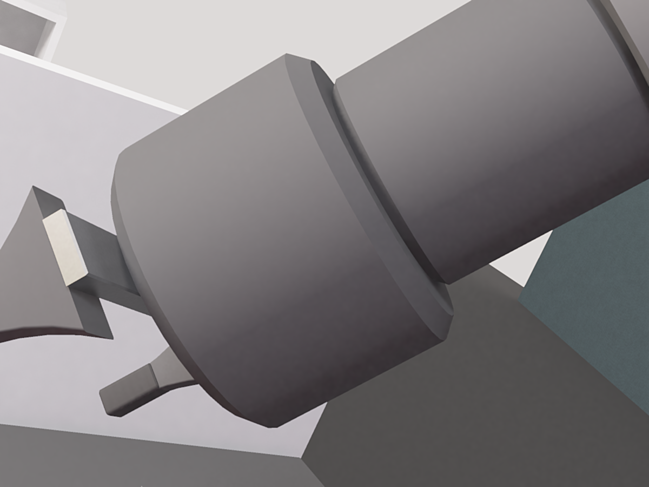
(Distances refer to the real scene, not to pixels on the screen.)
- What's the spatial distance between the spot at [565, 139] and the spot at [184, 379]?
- Close to 14.8 cm.
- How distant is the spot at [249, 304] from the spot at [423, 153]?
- About 5.2 cm, straight-line.
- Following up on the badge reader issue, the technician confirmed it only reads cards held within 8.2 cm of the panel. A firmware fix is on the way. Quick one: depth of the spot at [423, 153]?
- 23.1 cm.
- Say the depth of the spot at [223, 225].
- Somewhere near 22.8 cm.
